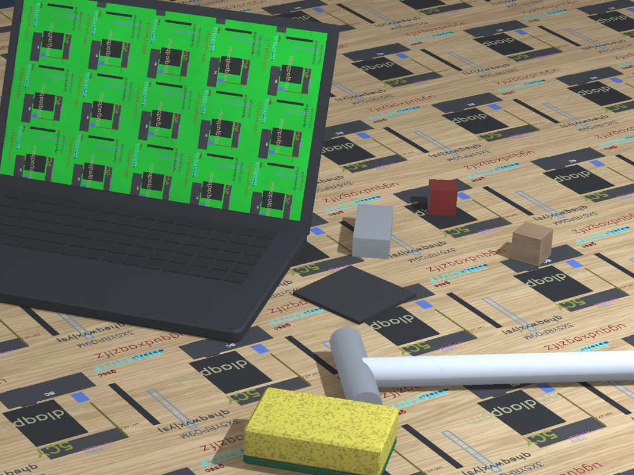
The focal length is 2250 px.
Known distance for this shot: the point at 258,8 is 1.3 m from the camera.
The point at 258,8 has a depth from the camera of 1.3 m.
